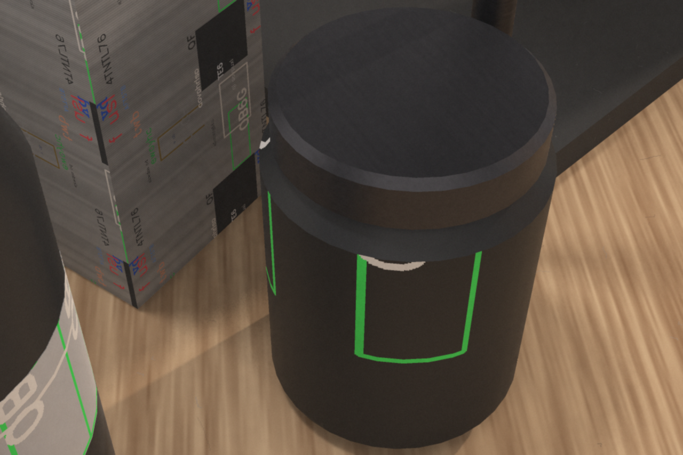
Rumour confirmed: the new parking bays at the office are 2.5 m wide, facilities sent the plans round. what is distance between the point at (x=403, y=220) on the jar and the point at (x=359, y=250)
0.013 m
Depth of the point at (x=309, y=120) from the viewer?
0.224 m
